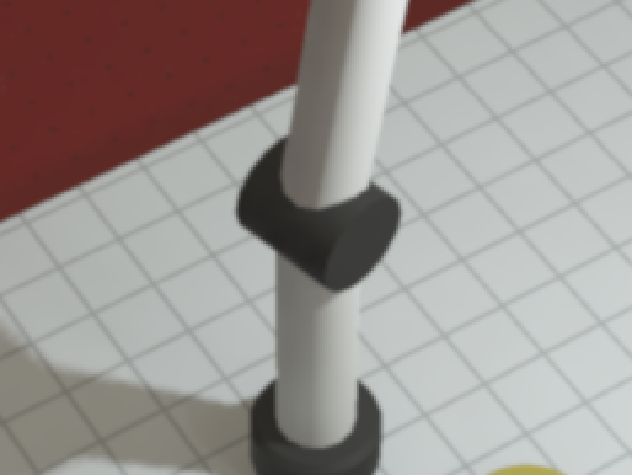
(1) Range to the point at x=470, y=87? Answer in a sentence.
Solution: Its depth is about 1.486 m.
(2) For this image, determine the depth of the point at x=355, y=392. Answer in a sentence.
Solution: I'd estimate 1.268 m.
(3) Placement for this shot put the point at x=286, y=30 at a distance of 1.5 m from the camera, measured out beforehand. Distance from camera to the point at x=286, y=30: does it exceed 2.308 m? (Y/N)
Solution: N
